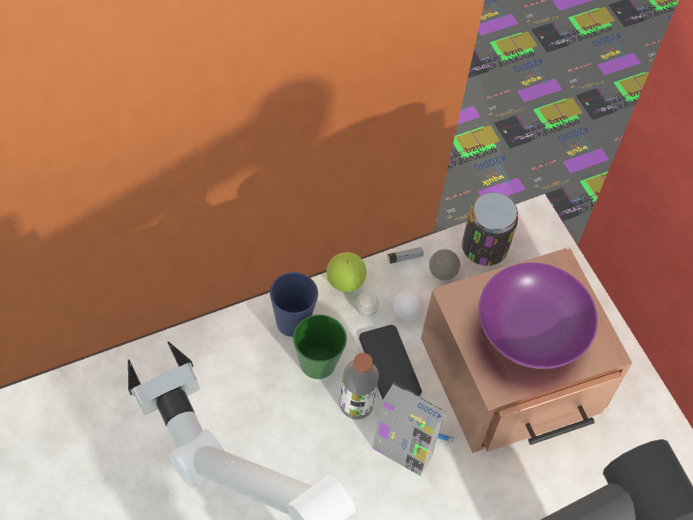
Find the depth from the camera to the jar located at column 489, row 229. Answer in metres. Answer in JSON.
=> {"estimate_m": 2.19}
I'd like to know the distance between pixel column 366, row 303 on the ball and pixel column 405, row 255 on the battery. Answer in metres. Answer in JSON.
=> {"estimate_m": 0.14}
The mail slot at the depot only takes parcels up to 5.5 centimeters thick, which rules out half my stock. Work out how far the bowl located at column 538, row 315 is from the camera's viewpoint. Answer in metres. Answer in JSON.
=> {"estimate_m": 2.04}
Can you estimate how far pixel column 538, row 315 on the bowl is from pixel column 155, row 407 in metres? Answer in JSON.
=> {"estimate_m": 0.64}
